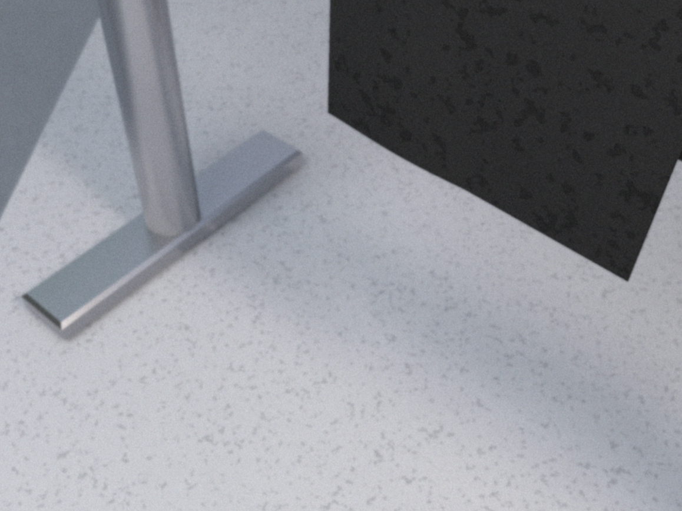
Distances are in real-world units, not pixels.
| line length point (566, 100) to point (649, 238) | 25.9 centimeters |
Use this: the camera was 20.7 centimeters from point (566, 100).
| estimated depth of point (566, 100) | 20.7 centimeters |
